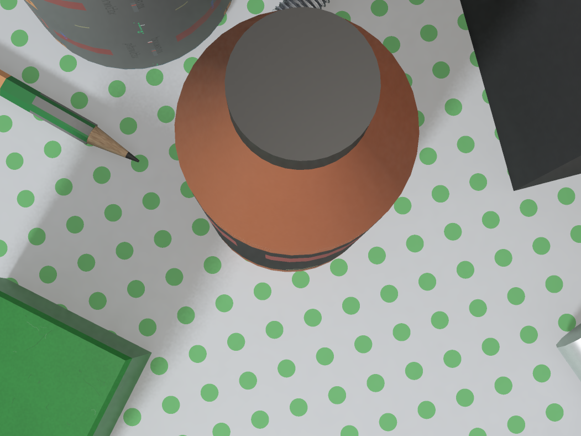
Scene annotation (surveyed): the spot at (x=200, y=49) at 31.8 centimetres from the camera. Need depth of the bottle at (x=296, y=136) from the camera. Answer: roughly 17.5 centimetres
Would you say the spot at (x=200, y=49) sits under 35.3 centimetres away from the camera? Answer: yes
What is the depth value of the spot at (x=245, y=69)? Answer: roughly 17.6 centimetres
